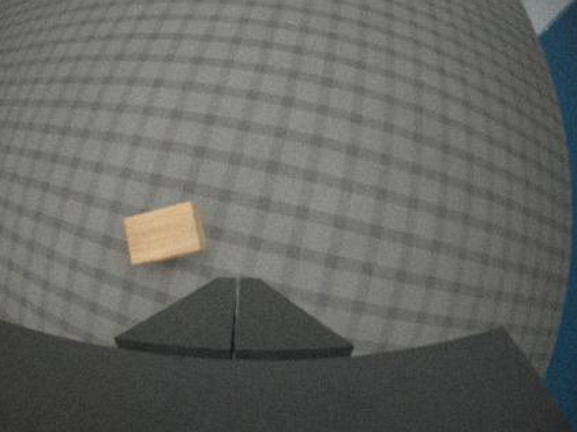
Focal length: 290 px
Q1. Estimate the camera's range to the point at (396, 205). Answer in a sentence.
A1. The camera sees the point at (396, 205) at a depth of 20.4 centimetres.

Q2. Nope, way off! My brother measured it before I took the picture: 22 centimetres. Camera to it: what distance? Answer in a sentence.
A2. Measured from the camera, the point at (396, 205) is 22 centimetres away.

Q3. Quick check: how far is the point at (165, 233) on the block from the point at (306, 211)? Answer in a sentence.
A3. The distance from the point at (165, 233) on the block to the point at (306, 211) is 10.2 centimetres.

